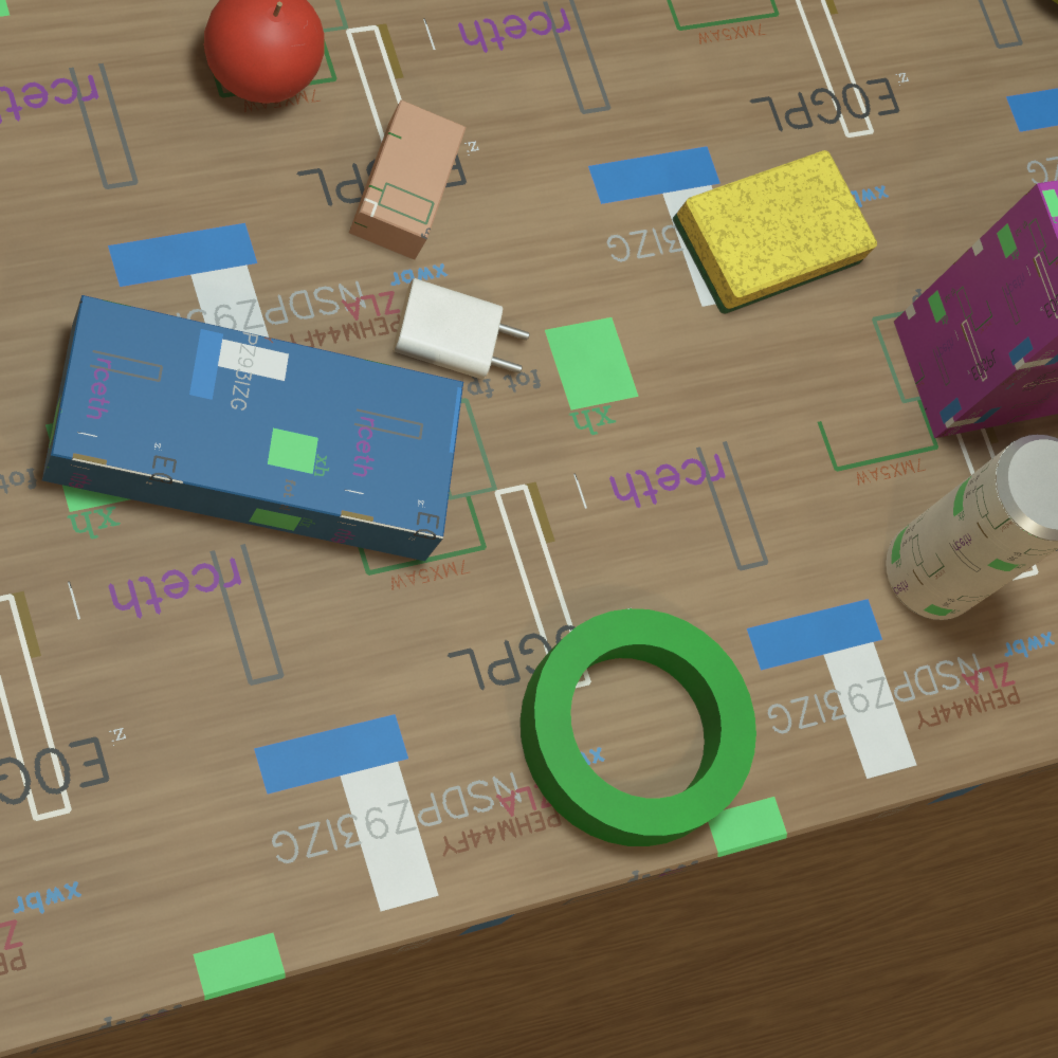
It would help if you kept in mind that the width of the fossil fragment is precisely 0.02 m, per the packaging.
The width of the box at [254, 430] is 0.09 m.
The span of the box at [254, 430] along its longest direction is 0.19 m.
